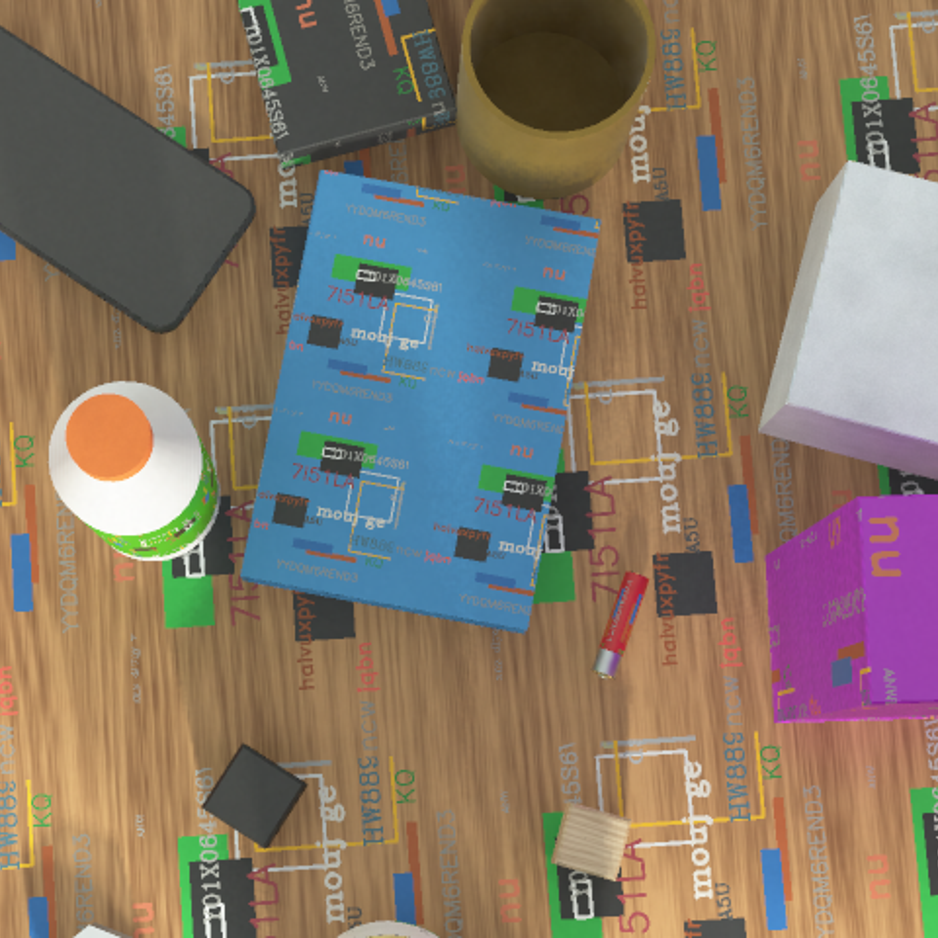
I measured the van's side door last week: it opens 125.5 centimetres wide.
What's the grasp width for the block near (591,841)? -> 2.6 centimetres.
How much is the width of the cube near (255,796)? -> 3 centimetres.
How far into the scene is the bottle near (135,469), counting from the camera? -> 84.3 centimetres.
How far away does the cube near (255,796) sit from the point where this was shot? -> 95.4 centimetres.
